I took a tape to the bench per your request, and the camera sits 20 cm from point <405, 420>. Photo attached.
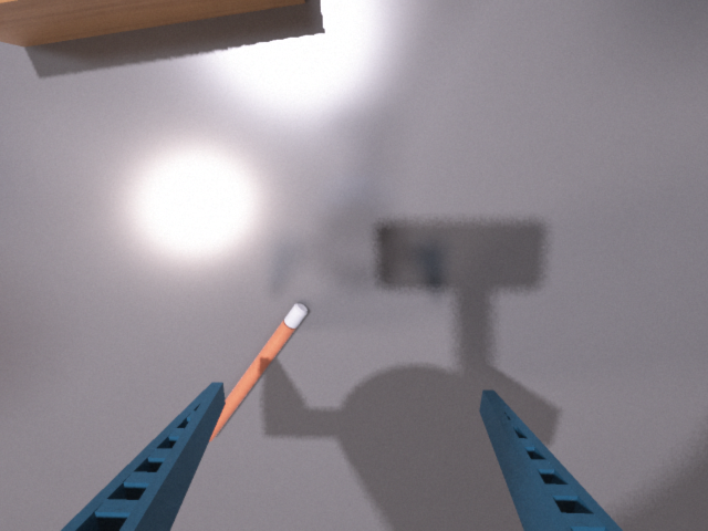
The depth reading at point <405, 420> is 20 cm.
